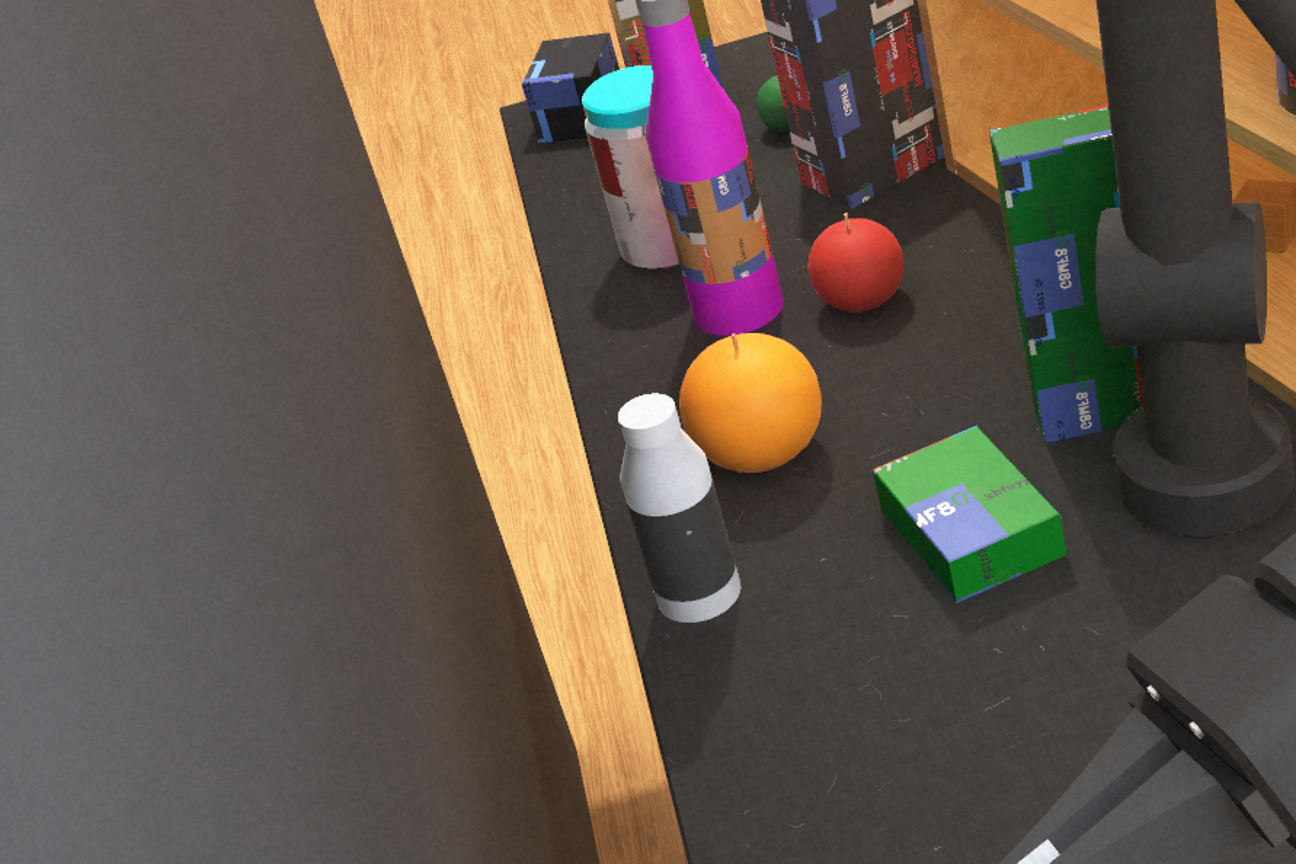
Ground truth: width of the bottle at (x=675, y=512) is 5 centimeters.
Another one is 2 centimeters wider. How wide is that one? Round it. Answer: 7 centimeters
